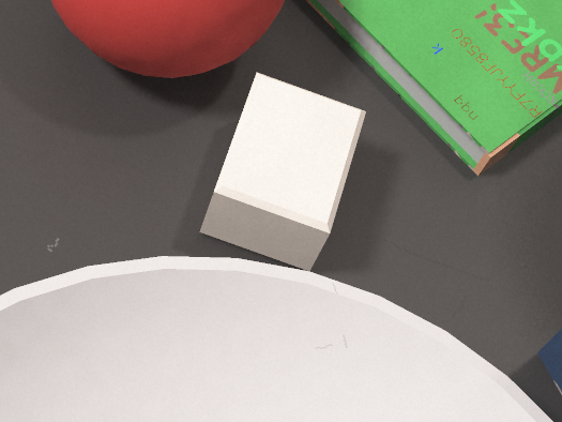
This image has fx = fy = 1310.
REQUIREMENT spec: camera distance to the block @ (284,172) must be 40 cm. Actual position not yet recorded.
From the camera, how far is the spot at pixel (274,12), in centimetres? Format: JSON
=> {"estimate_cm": 31.9}
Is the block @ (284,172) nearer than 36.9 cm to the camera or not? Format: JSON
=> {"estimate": true}
